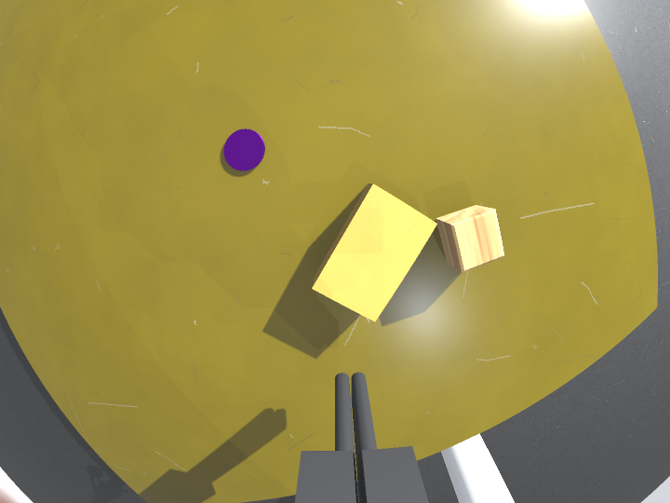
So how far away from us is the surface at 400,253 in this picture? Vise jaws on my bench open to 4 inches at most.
5.6 inches
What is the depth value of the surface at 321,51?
5.5 inches
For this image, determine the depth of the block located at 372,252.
5.6 inches
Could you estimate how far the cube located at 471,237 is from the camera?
5.4 inches
